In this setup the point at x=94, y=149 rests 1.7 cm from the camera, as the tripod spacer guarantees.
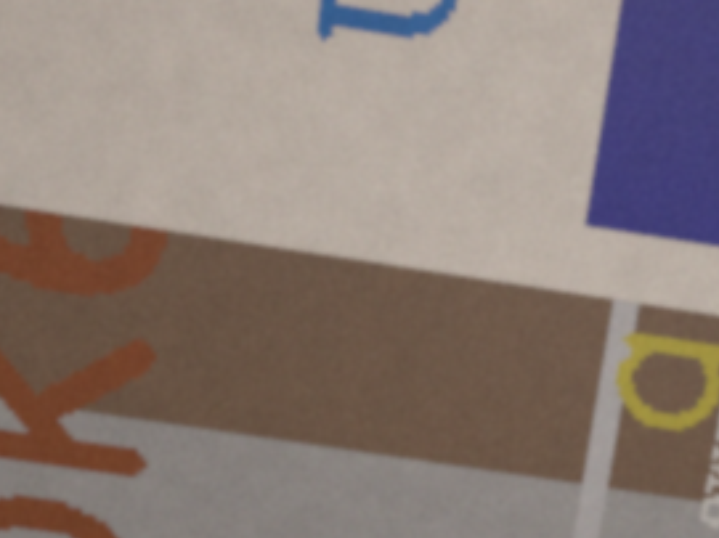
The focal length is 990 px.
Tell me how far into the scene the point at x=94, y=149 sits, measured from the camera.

1.7 cm

